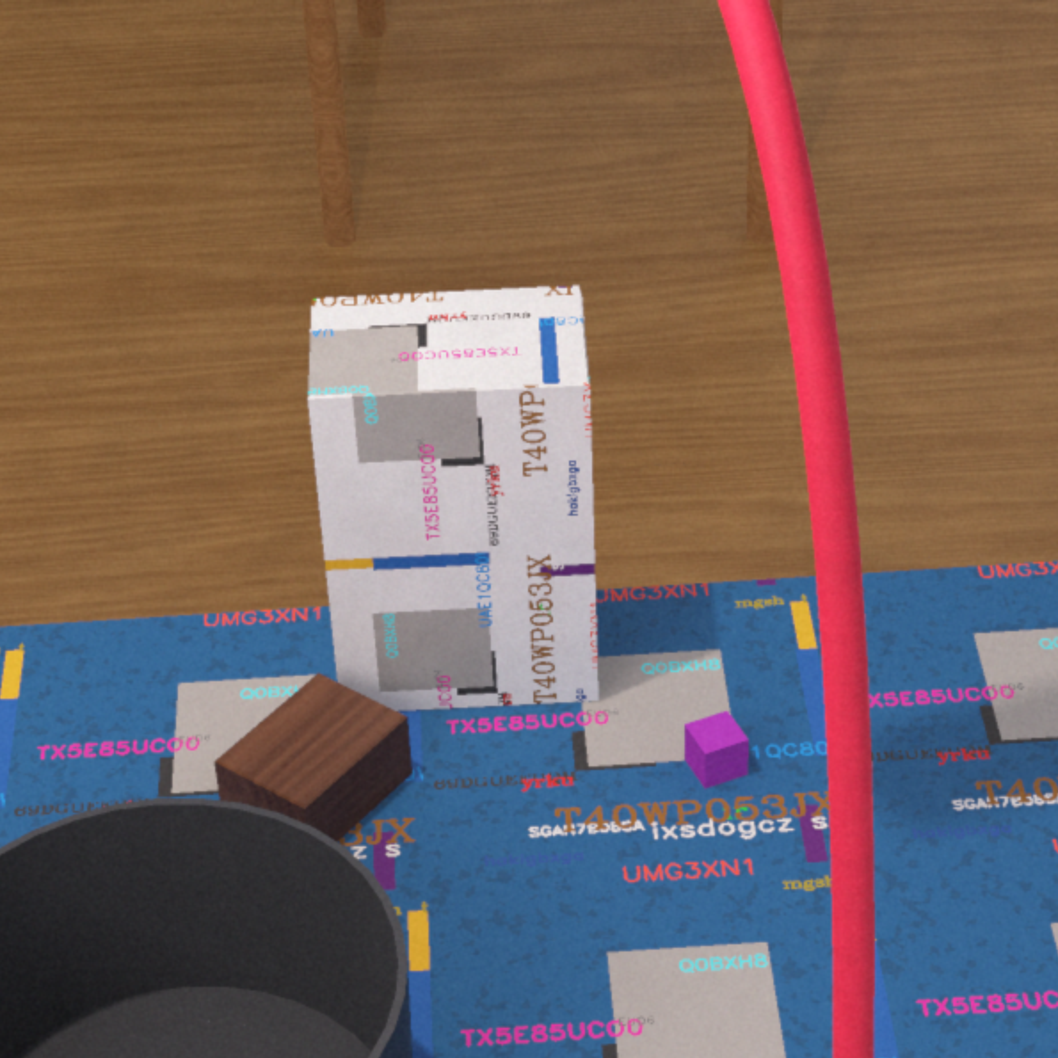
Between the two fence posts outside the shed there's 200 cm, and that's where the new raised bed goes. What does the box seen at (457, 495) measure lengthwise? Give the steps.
Distance ≈ 114.1 cm
Opposite edges: (443, 292), (464, 706)
Size in pixels = √((464 − 443)² + (706 − 292)²) = 415 px
Focal length ≈ 2860 px
Real size = distance × size in pixels / focal length = 114.1 × 415 / 2860 = 16.6 cm
